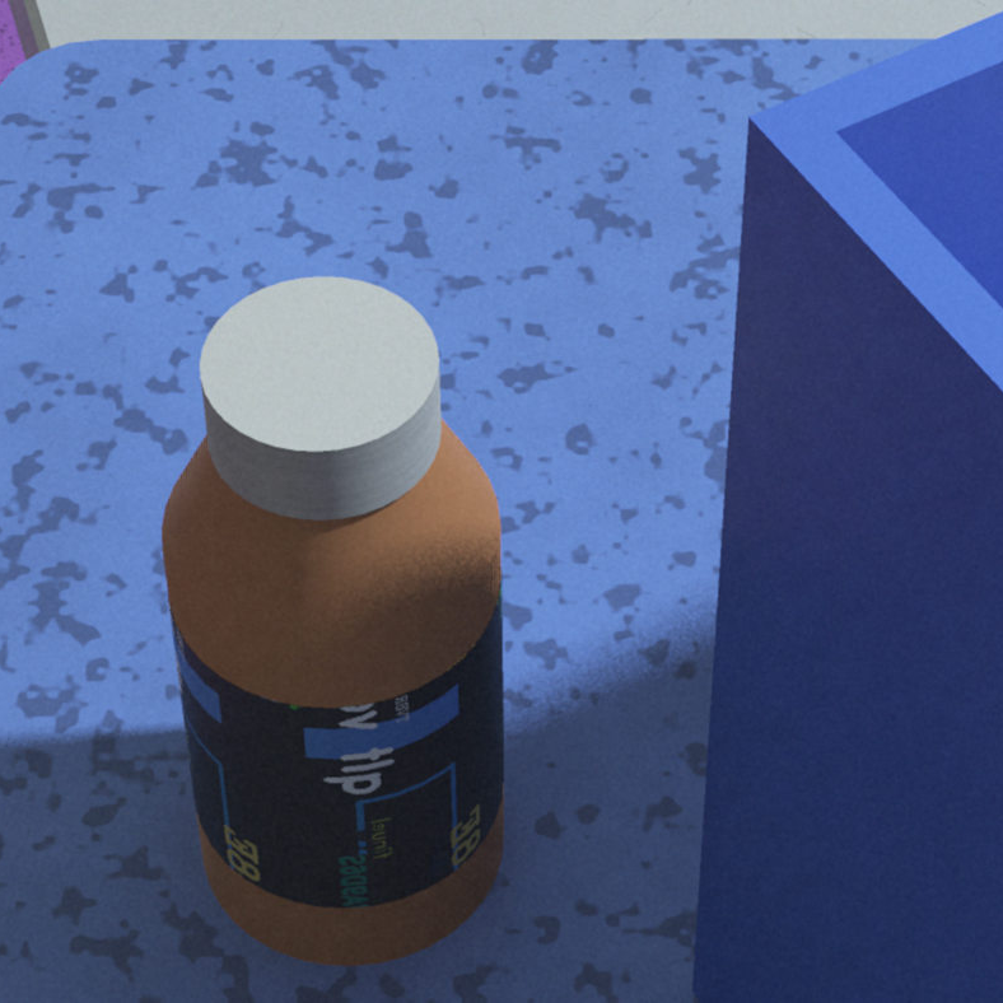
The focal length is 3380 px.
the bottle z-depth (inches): 17
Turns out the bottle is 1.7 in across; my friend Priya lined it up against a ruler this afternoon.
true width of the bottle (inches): 1.7
